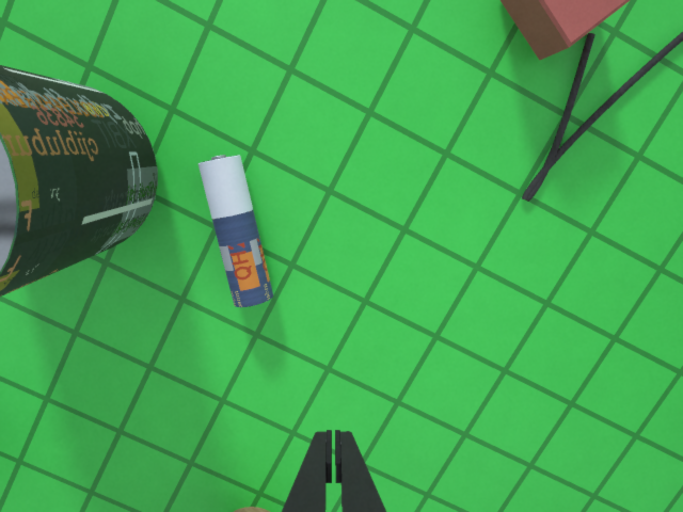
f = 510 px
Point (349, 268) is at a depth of 9 in.
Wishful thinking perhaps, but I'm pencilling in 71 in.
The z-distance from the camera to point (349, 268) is 9 in.
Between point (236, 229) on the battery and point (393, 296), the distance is 3 in.
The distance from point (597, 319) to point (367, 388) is 5 in.
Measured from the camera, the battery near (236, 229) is 9 in away.
